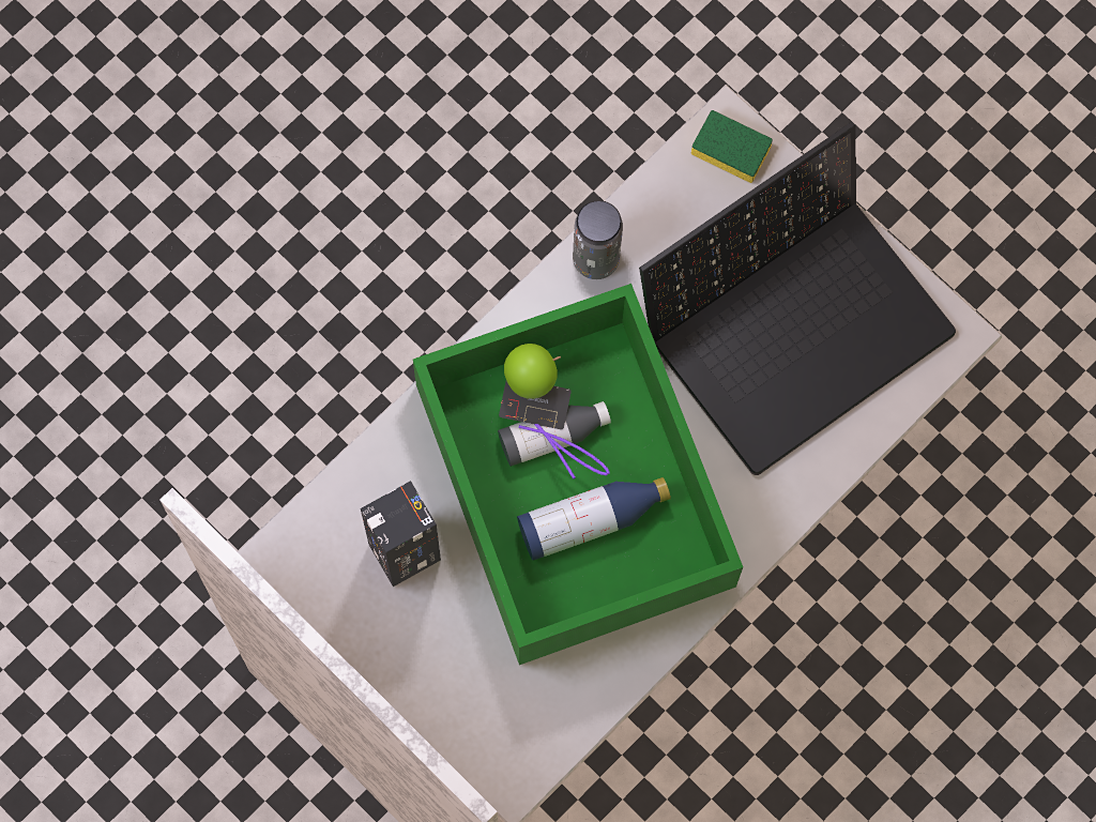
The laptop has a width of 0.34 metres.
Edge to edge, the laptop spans 0.34 metres.
